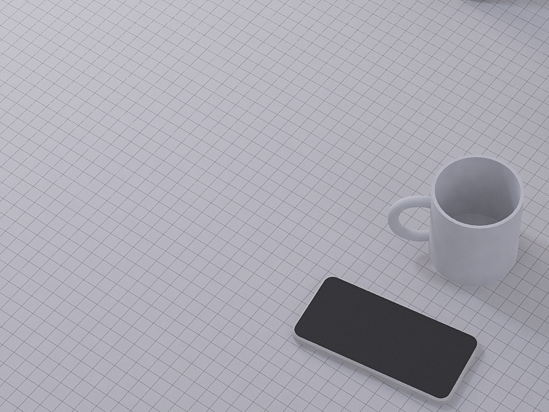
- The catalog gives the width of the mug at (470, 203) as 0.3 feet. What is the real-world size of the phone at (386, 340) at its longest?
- 0.4 feet end to end.
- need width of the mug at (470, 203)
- 0.3 feet
